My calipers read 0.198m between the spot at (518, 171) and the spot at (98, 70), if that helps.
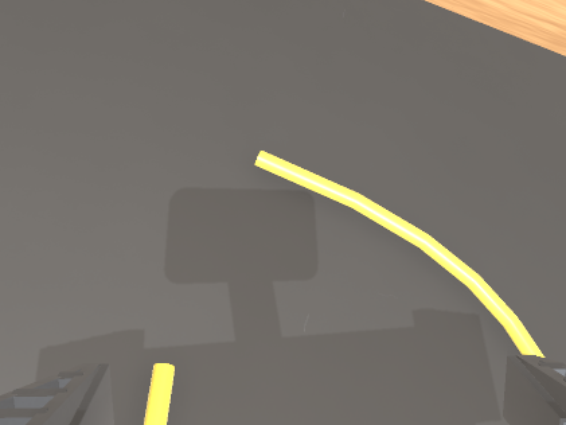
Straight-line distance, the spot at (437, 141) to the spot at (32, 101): 0.178m.
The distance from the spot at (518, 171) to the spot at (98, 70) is 0.198m.
